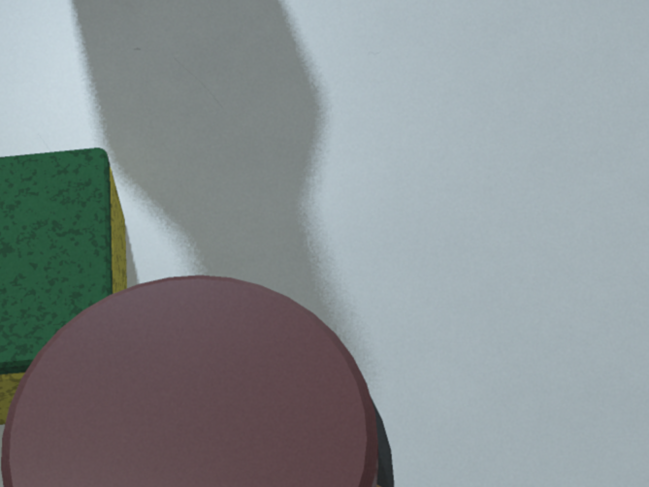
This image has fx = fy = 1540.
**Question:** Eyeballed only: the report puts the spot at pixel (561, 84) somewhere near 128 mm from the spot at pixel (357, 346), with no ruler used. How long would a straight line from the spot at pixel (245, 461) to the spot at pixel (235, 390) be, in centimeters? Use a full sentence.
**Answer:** Between the spot at pixel (245, 461) and the spot at pixel (235, 390), the distance is 1.4 centimeters.

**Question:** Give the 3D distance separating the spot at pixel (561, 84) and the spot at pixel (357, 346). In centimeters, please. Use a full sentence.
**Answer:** The 3D distance between the spot at pixel (561, 84) and the spot at pixel (357, 346) comes to 10.6 centimeters.

